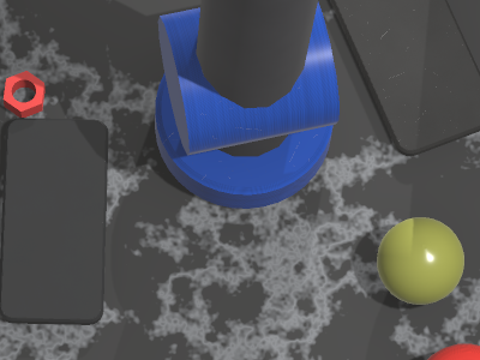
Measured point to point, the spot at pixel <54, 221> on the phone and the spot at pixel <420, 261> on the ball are 0.8 feet apart.
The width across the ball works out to 0.2 feet.
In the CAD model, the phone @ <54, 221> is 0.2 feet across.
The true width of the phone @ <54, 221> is 0.2 feet.
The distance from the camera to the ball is 5.7 feet.
